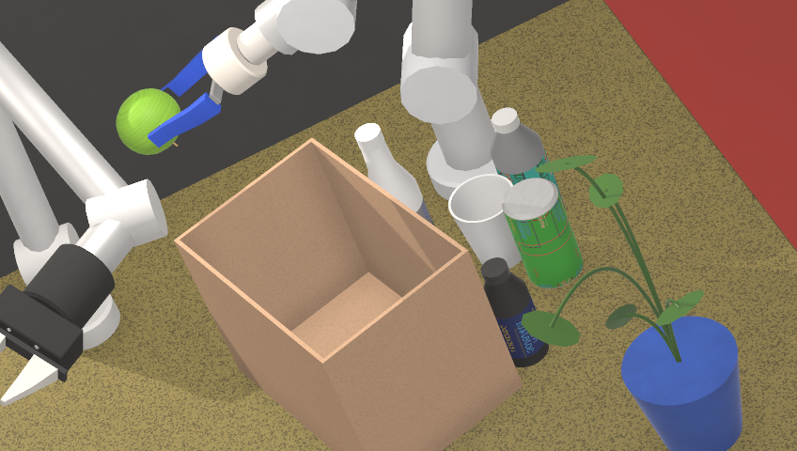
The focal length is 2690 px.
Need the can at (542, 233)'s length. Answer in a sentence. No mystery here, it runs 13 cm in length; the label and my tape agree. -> It's 13 cm long.
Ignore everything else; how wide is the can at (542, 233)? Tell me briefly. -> 6 cm wide.
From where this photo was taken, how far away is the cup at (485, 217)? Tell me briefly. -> 307 cm from the camera.
